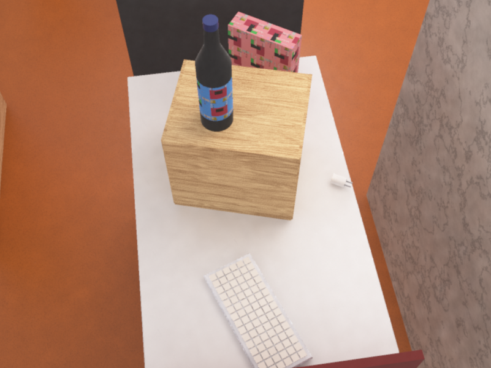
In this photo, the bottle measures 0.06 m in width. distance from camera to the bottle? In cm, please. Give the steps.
Physical size = 6.0 cm, as given
Edges: (196, 73), (231, 72)
Size in pixels = √((231 - 196)² + (73 - 72)²) = 35 px
Focal length ≈ 610 px
Depth = focal length × physical size / size in pixels = 610 × 6.0 / 35 = 104.6 cm
